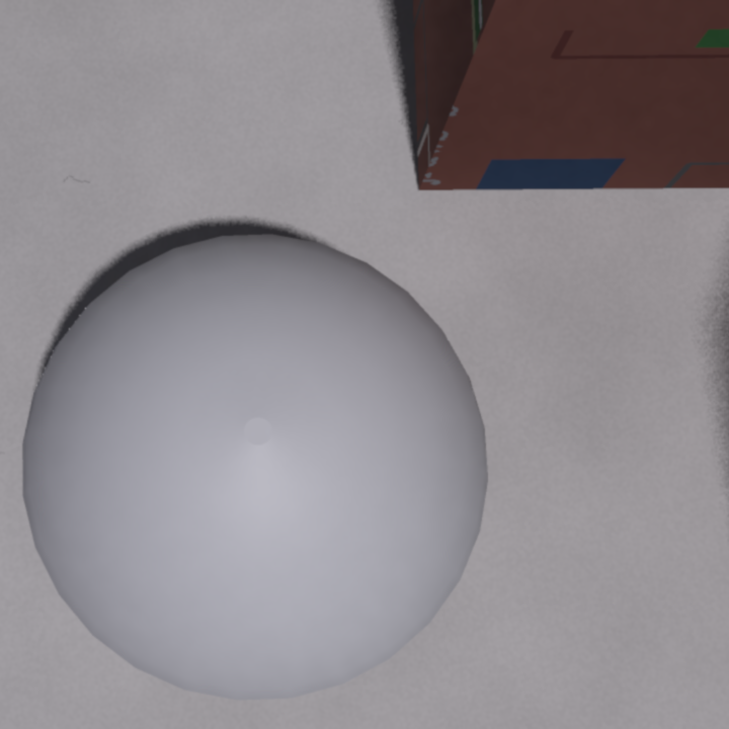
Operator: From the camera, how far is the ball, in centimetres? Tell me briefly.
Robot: The ball sits about 18.2 centimetres away.
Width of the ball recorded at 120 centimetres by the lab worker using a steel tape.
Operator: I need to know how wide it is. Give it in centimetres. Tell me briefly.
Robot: Roughly 6.3 centimetres. The 120 centimetres figure must have the wrong number or unit.
